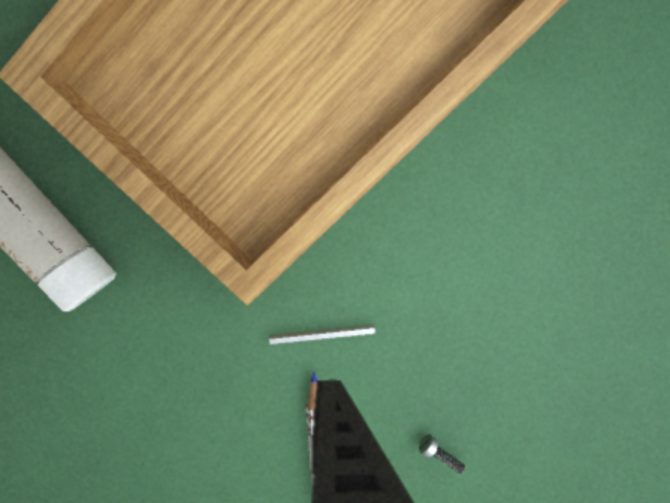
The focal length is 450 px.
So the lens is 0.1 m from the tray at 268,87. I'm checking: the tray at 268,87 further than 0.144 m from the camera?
No
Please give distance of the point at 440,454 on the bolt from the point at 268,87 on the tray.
0.102 m
